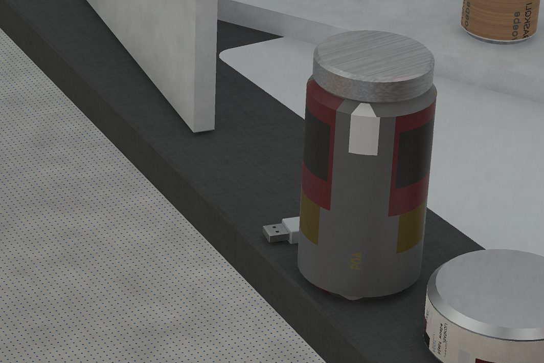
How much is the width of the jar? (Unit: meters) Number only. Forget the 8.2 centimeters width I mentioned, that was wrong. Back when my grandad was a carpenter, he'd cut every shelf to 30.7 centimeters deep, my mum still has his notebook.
0.066
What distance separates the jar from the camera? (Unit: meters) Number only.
0.892
